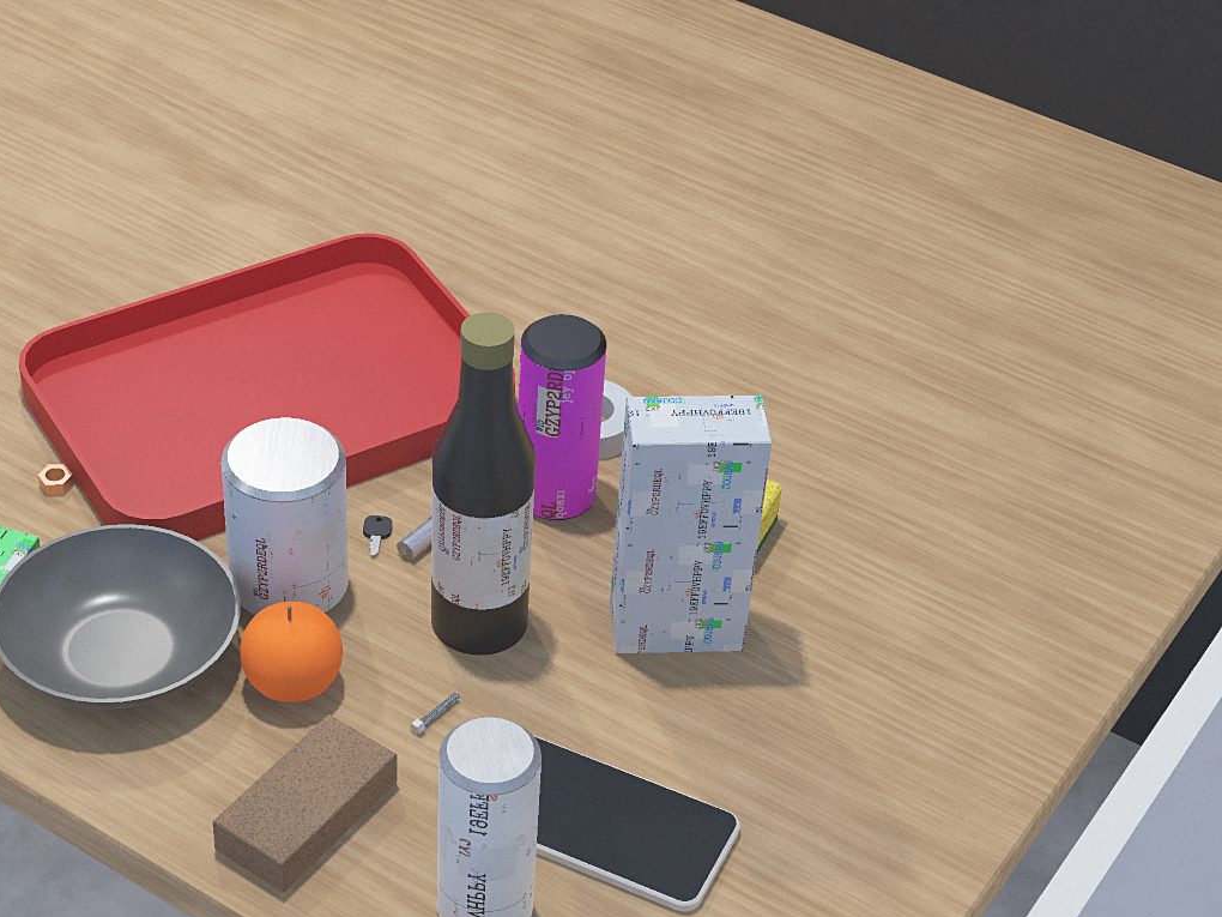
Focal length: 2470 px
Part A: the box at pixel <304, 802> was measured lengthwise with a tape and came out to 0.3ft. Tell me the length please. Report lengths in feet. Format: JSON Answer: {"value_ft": 0.3}
